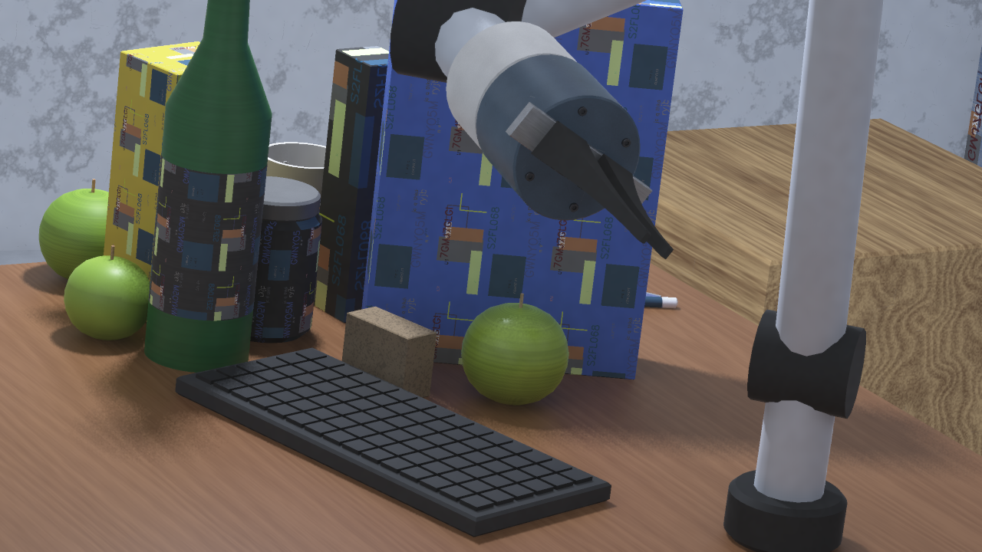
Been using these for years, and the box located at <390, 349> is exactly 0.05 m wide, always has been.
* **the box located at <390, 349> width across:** 0.05 m
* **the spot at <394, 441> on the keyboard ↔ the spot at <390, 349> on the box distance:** 0.14 m
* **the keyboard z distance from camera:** 2.82 m
